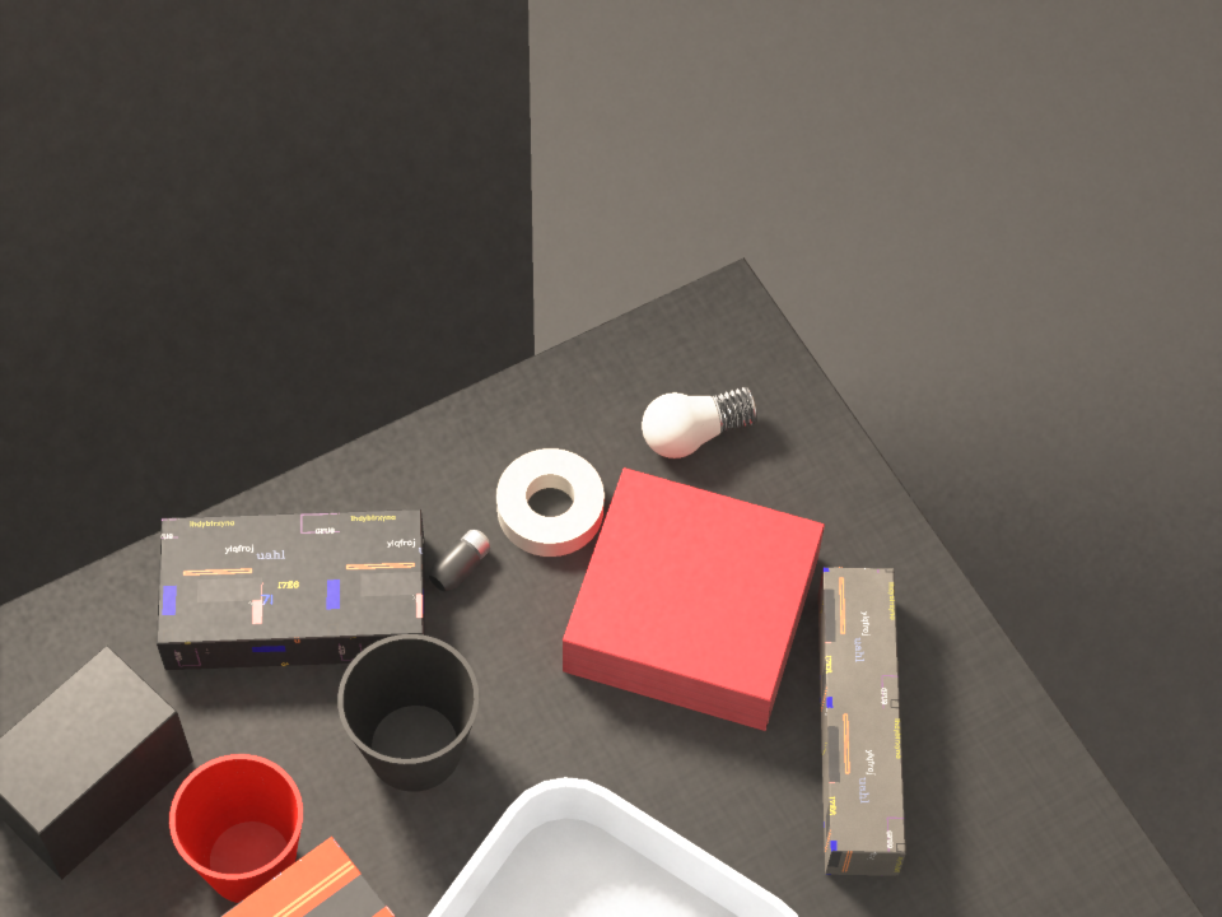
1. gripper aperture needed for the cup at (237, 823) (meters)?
0.08 m.
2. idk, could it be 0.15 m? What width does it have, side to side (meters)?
0.08 m.
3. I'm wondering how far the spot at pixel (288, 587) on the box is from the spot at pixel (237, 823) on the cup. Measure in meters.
0.15 m.
